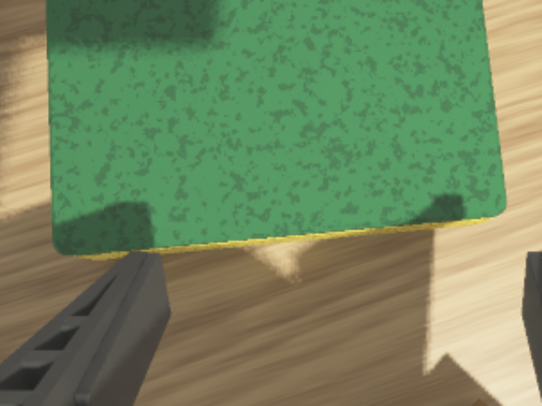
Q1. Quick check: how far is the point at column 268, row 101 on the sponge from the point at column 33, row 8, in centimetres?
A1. It's about 7.9 cm.

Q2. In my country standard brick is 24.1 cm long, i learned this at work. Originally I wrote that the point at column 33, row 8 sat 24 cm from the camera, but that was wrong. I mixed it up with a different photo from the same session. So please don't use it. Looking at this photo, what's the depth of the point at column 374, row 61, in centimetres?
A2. About 18.2 cm.

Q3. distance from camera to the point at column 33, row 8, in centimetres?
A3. I'd estimate 21.8 cm.

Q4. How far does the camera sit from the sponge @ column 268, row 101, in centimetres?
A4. 18.3 cm, roughly.

